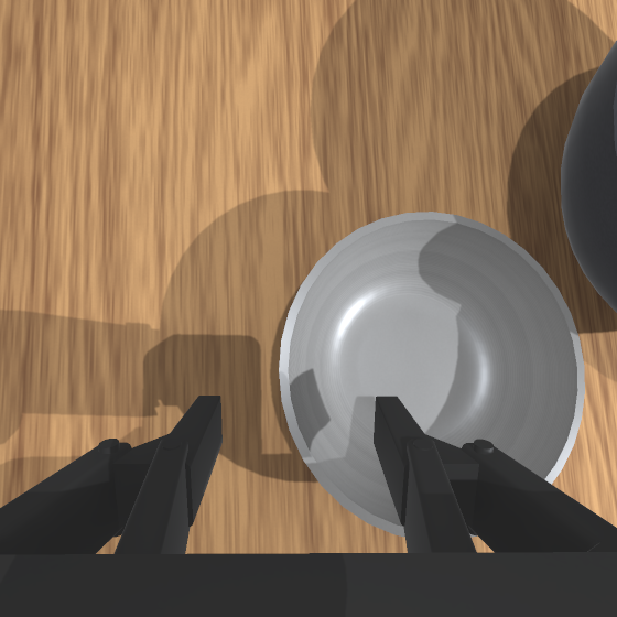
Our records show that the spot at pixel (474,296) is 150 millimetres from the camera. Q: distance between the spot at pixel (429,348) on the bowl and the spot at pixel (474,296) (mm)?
26 millimetres
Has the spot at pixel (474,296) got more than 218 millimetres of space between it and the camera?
no
